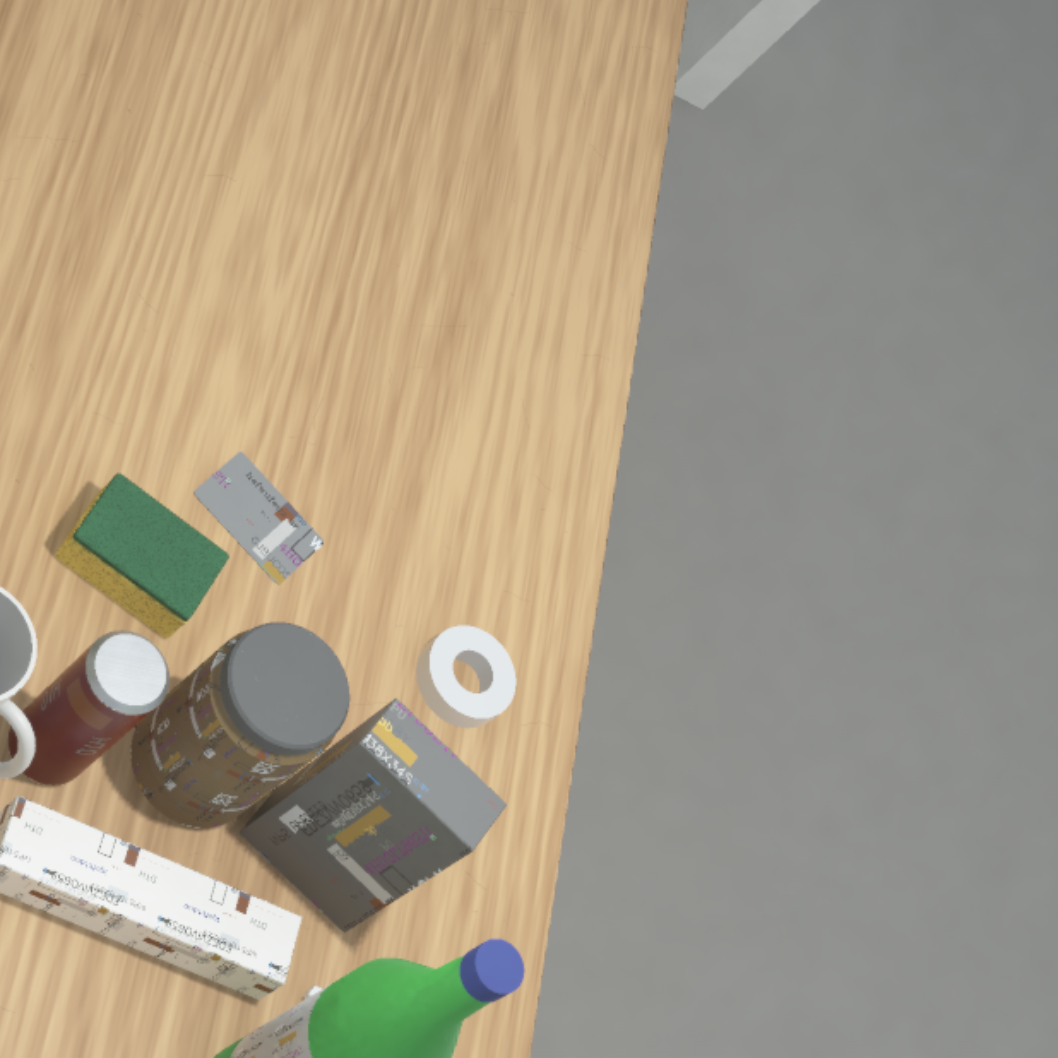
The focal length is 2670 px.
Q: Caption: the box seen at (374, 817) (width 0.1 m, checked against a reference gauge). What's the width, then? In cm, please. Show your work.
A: Physical size ~ 10.0 cm, as given
Answer: 10.0 cm
